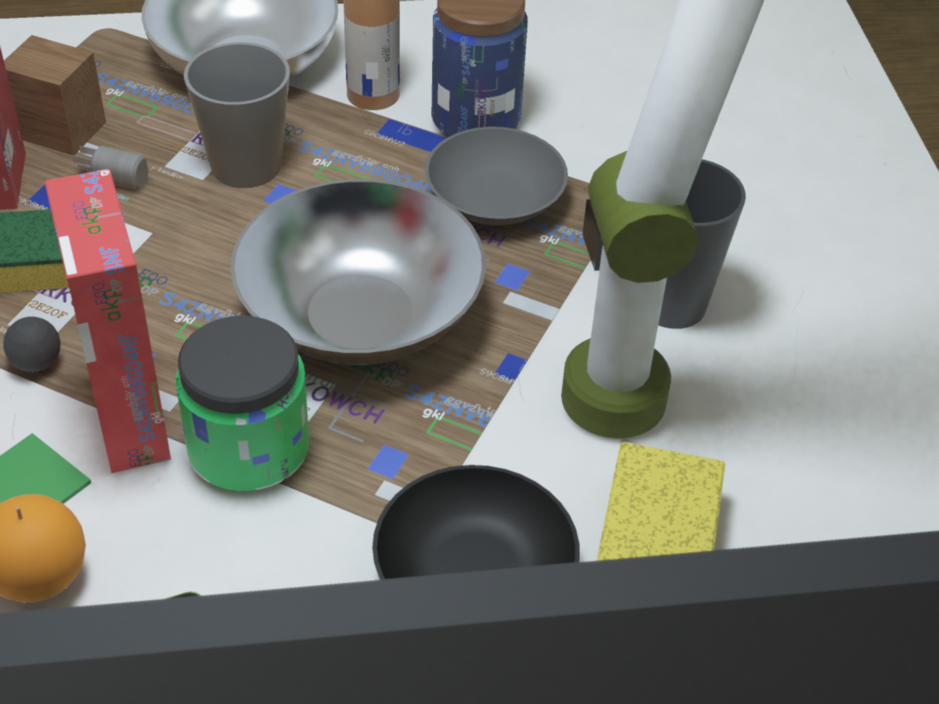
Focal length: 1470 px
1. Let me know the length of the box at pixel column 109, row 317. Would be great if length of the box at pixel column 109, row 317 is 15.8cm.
20.5cm
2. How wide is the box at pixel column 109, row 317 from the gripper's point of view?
4cm
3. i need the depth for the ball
104.2cm
